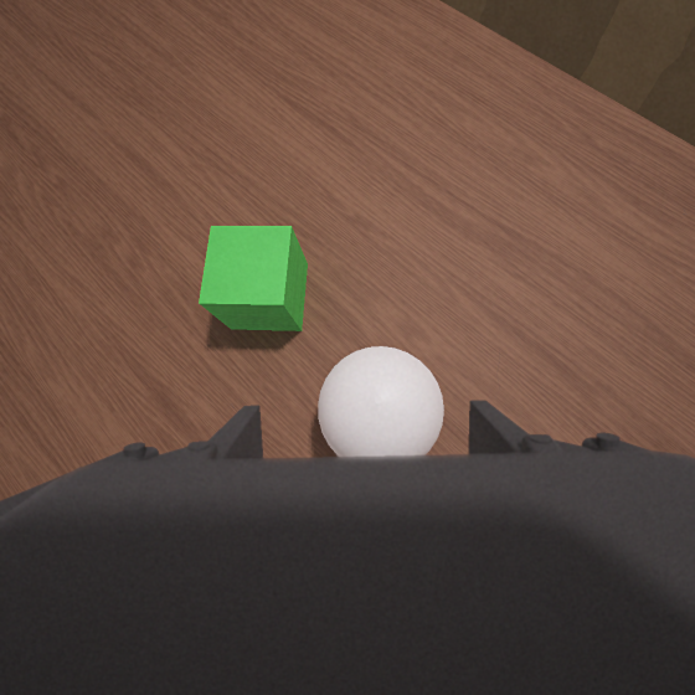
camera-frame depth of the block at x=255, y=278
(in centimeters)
23 cm.

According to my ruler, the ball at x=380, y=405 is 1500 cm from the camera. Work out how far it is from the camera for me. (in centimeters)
It looks closer to 19 cm, so I'd double-check that 1500 cm.

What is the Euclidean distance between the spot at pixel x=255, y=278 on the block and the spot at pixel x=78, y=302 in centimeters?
16 cm.

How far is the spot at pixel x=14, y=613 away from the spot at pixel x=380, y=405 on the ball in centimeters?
16 cm.

